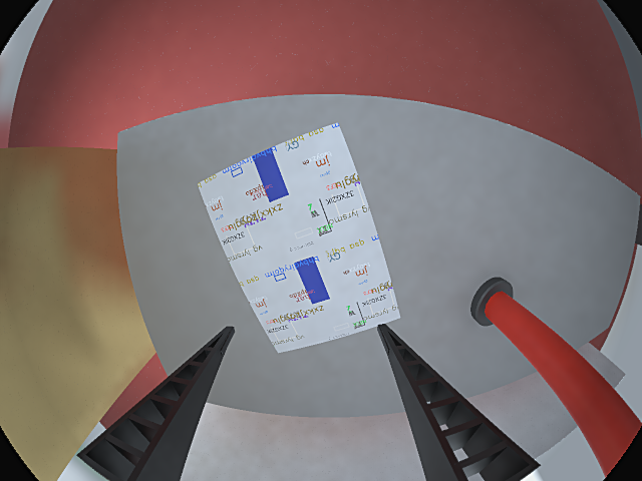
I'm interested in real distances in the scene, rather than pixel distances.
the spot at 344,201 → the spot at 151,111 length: 1215 mm
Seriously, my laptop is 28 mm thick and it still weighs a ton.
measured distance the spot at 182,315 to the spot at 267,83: 935 mm
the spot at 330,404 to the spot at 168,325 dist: 357 mm
